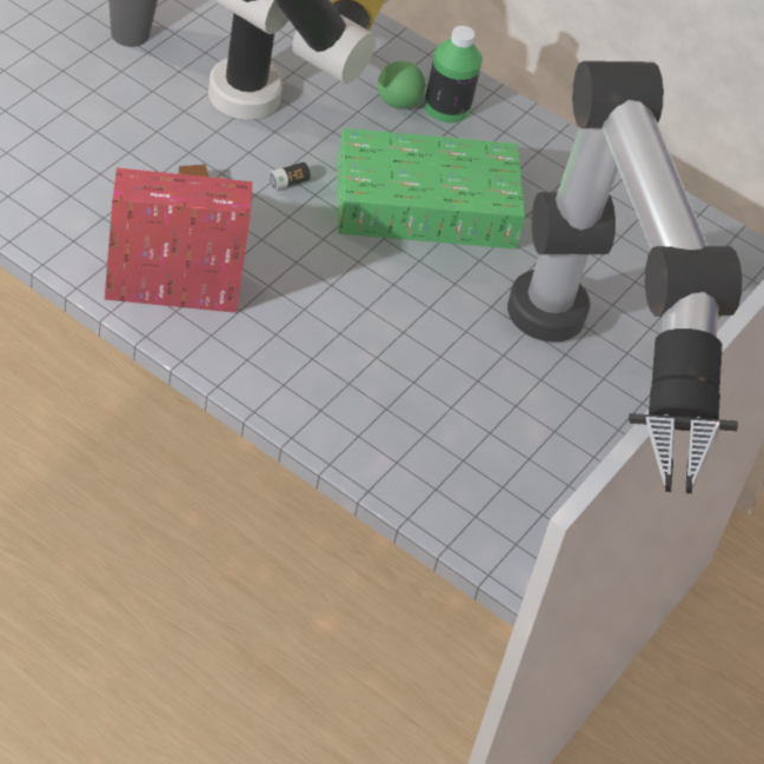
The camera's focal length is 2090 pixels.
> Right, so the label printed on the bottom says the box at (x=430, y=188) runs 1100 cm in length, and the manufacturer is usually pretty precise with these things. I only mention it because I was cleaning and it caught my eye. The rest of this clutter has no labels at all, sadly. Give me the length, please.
Roughly 24 cm. The 1100 cm figure must have the wrong number or unit.
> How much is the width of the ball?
about 6 cm
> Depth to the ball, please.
about 286 cm
